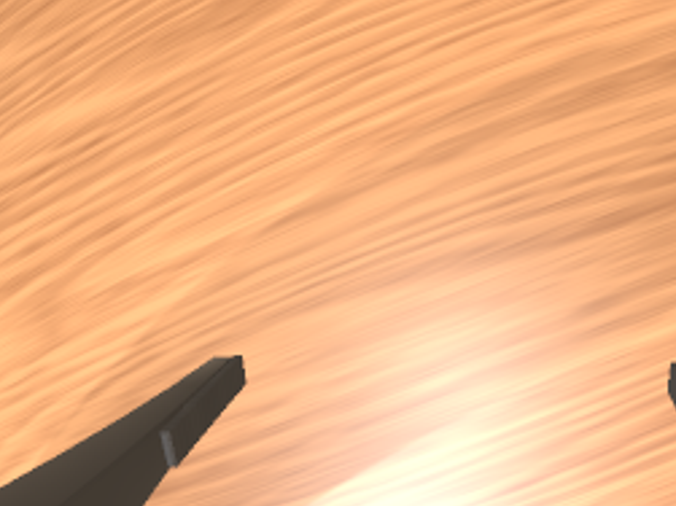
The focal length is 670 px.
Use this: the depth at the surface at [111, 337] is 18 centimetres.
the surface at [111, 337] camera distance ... 18 centimetres
